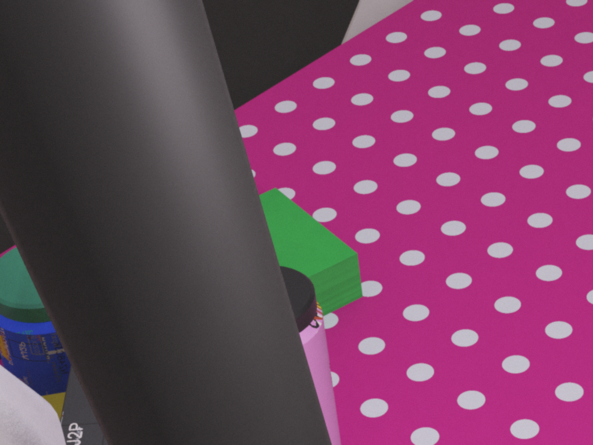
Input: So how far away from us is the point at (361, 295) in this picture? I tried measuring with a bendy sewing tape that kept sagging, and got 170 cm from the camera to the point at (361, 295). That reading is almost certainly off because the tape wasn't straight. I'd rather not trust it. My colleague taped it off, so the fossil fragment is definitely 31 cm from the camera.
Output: 125.5 cm.
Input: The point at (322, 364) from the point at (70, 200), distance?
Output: 60.9 cm.
